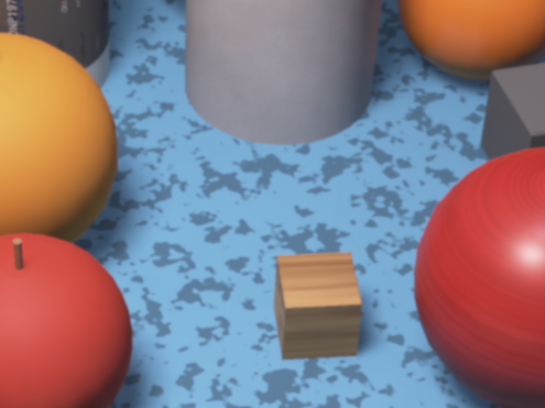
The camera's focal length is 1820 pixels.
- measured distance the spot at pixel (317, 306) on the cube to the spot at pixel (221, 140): 115 millimetres
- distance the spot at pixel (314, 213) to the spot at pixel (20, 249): 146 millimetres
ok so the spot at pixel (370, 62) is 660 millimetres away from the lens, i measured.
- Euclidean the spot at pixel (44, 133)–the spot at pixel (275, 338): 100 millimetres
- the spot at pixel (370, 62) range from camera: 660 millimetres
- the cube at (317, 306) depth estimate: 563 millimetres
